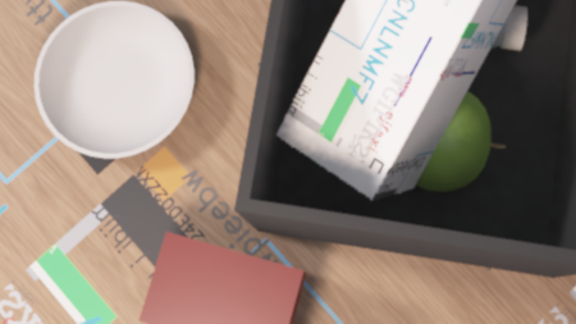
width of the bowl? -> 10.7 cm
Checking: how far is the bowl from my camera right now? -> 78.2 cm
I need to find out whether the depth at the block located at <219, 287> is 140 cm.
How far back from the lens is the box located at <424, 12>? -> 63.2 cm
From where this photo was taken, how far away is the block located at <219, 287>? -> 69.3 cm
